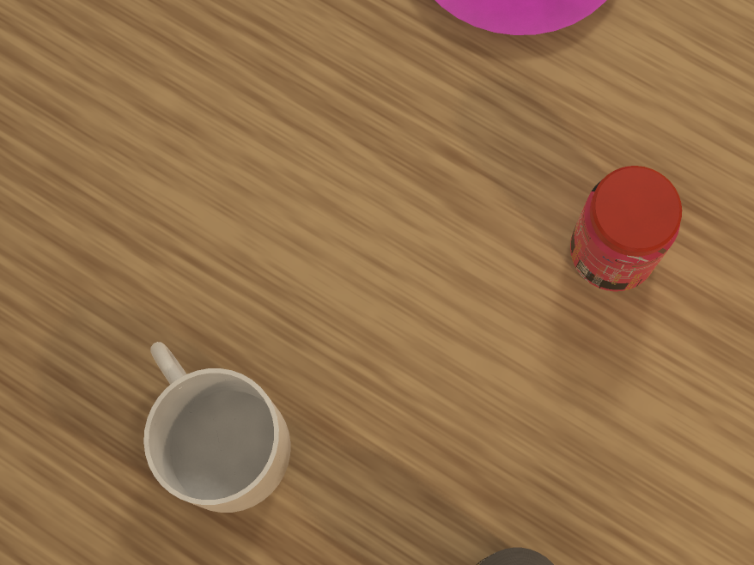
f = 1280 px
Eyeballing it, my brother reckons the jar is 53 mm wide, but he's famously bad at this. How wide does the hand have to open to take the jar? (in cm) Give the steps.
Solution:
Depth ≈ 82.9 cm
Opposite edges: (584, 208), (667, 249)
Apparent size = √((667 - 584)² + (249 - 208)²) = 93 px
Actual size = depth × apparent size / focal length = 82.9 × 93 / 1280 = 6.0 cm
